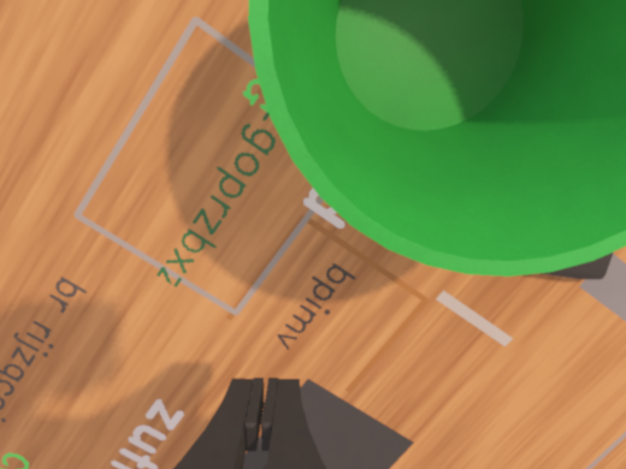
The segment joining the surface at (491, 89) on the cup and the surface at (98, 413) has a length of 7.1 in.
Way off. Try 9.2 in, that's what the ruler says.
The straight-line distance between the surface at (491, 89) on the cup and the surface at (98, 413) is 9.2 in.
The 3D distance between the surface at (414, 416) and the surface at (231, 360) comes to 3.7 in.
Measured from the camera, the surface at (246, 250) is 8.9 in away.
